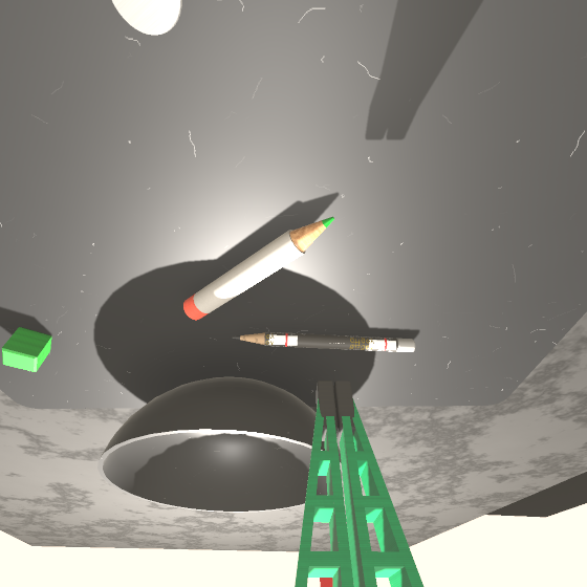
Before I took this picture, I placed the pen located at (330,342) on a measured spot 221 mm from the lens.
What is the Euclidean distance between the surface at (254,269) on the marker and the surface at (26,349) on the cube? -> Approximately 171 mm
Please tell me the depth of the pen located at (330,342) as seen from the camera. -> 221 mm
